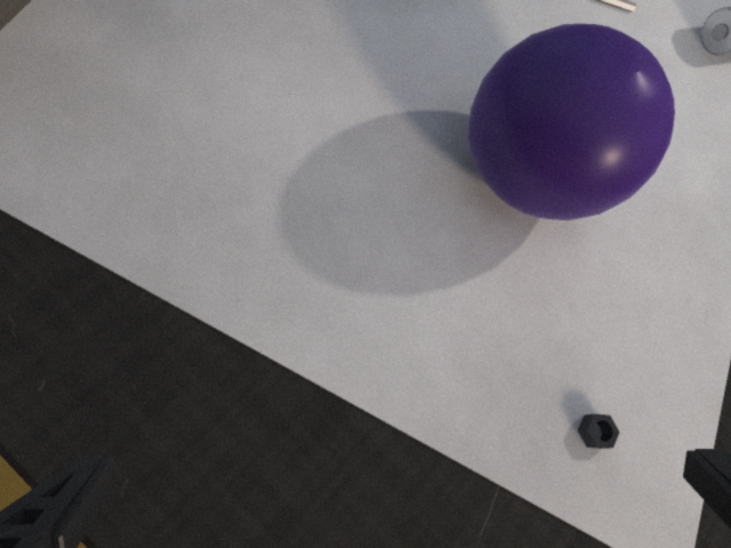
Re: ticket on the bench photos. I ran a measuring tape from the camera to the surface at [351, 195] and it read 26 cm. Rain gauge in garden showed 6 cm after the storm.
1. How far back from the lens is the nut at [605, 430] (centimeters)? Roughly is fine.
The camera is 26 cm from the nut at [605, 430].
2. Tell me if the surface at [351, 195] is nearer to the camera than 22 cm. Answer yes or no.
no
